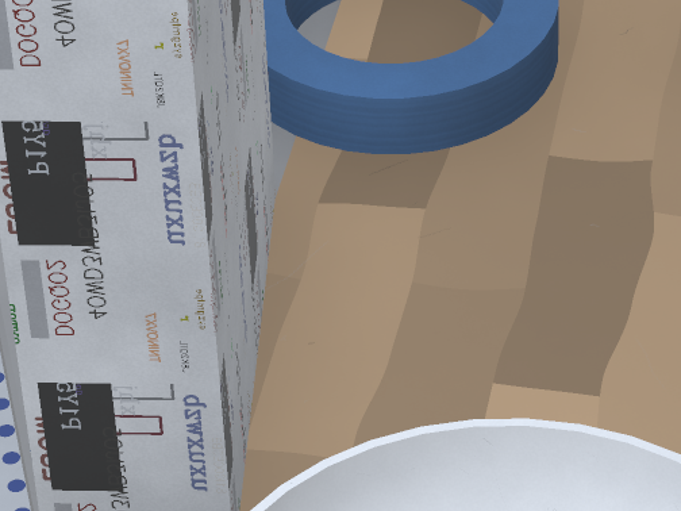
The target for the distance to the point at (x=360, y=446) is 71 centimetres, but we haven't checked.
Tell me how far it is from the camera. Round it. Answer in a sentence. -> The z-distance from the camera to the point at (x=360, y=446) is 88 centimetres.
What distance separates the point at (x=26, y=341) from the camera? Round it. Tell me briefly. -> The depth of the point at (x=26, y=341) is 87 centimetres.
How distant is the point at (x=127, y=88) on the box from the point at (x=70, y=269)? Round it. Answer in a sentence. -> The segment joining the point at (x=127, y=88) on the box and the point at (x=70, y=269) has a length of 7 centimetres.
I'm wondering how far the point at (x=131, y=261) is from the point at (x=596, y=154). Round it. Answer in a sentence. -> The point at (x=596, y=154) and the point at (x=131, y=261) are 26 centimetres apart.
